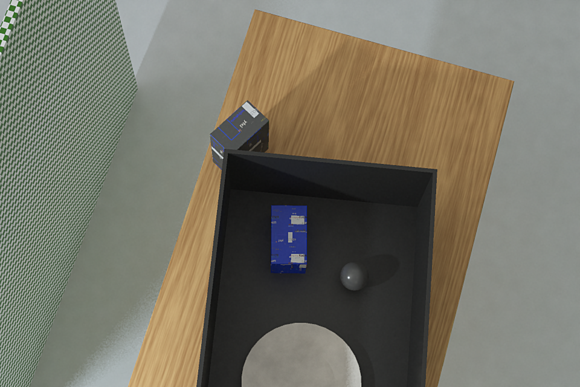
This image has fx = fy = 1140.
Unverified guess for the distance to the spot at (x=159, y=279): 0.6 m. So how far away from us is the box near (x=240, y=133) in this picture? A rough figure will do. 2.2 m
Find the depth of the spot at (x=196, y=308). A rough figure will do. 2.3 m
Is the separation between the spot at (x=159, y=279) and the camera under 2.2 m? no
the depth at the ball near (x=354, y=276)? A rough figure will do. 2.2 m
